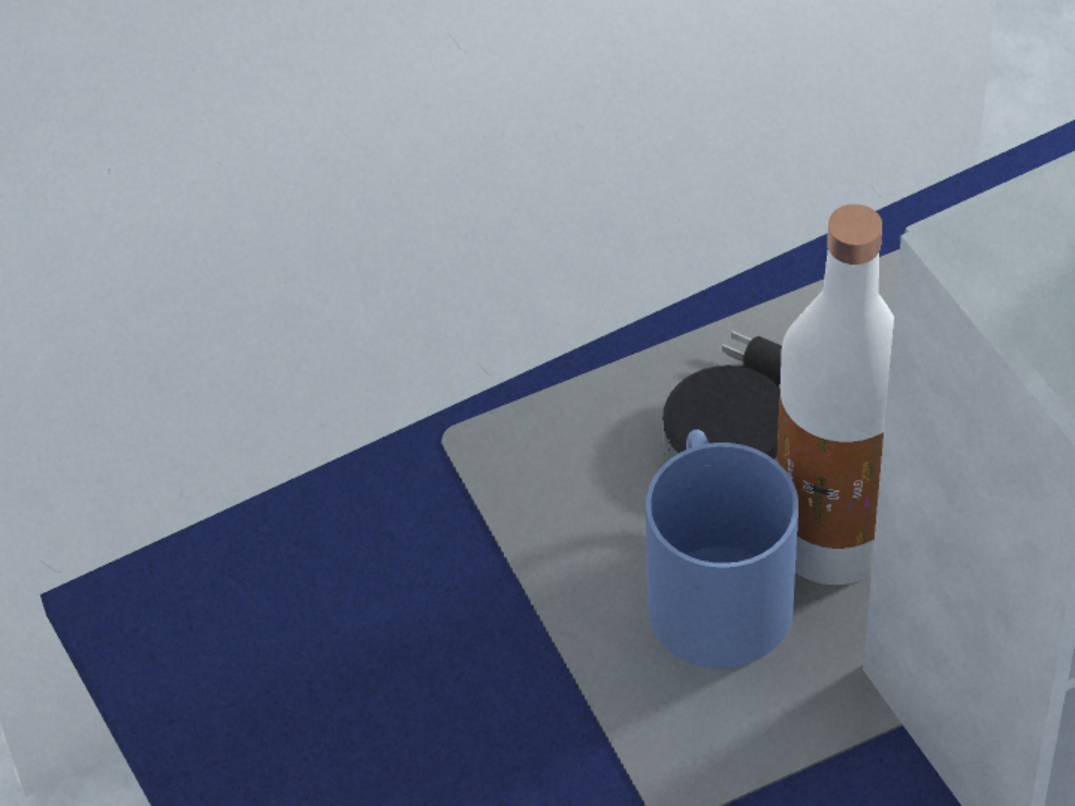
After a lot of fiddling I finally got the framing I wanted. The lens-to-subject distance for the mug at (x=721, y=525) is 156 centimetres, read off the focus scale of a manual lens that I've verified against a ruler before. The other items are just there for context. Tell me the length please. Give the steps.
Distance from the camera ~ 156.0 cm (from the question)
Edges: (722, 443), (722, 667)
Size in the image = 667 - 443 = 224 px
Focal length ~ 3000 px
Real size = distance from the camera * size in the image / focal length = 156.0 * 224 / 3000 = 11.6 cm
